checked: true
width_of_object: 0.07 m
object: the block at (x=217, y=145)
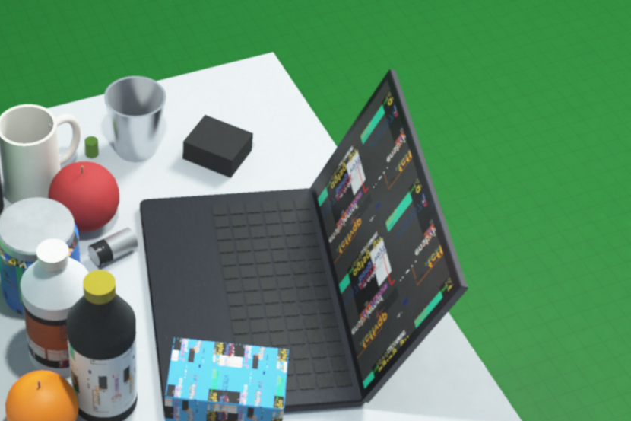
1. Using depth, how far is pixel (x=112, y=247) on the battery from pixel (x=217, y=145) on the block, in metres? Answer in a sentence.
Measured point to point, pixel (x=112, y=247) on the battery and pixel (x=217, y=145) on the block are 0.19 m apart.
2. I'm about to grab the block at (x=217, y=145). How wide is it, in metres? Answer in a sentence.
Measured across, the block at (x=217, y=145) comes to 0.07 m.
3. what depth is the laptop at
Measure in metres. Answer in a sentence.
The laptop sits 1.3 m from the camera.
